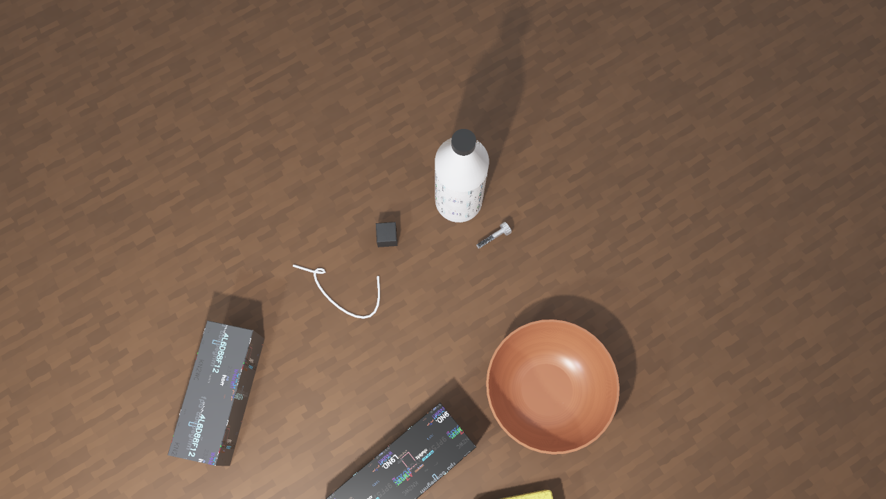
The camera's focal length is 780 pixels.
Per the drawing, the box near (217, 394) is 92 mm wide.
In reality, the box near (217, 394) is 92 mm wide.
